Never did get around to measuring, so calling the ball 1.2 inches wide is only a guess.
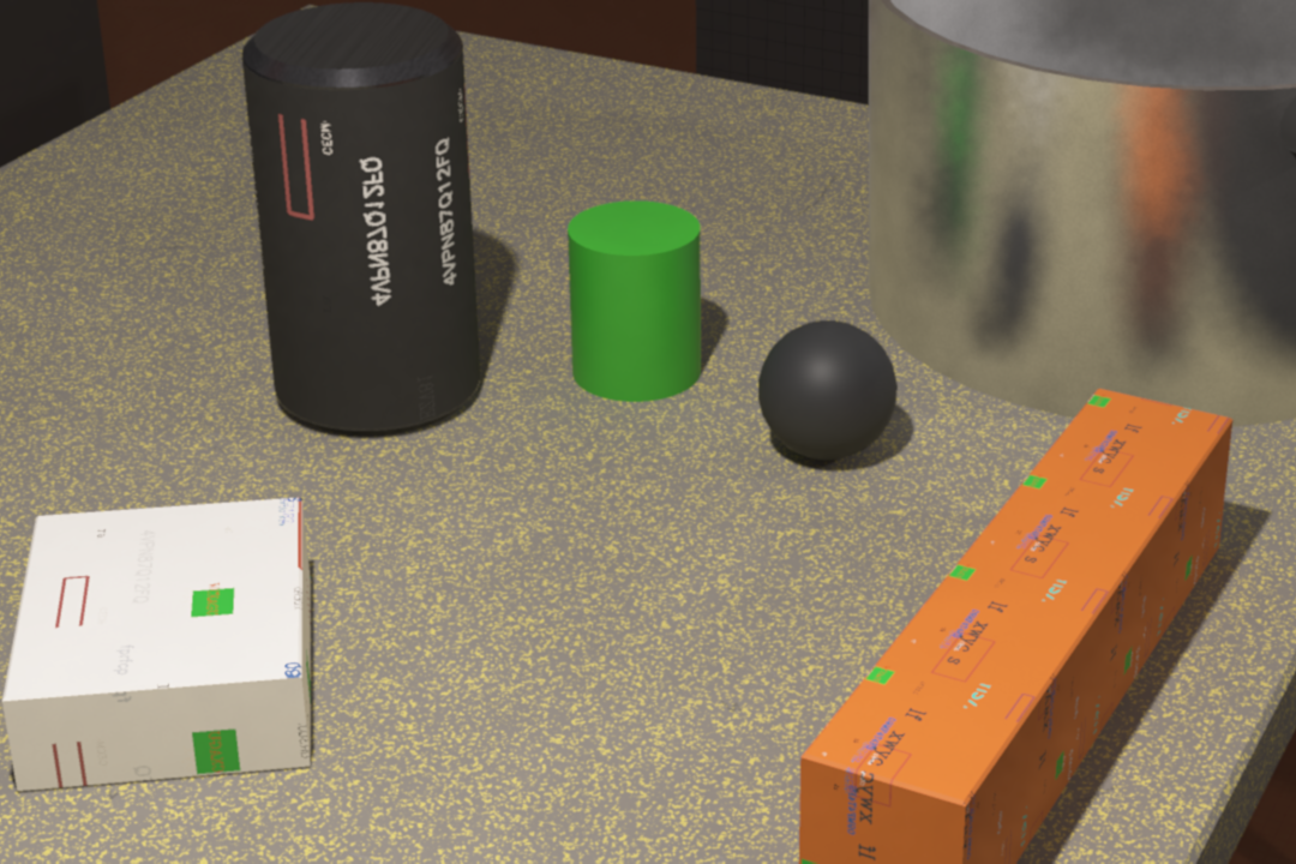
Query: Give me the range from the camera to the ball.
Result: about 29.8 inches
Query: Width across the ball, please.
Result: about 1.6 inches
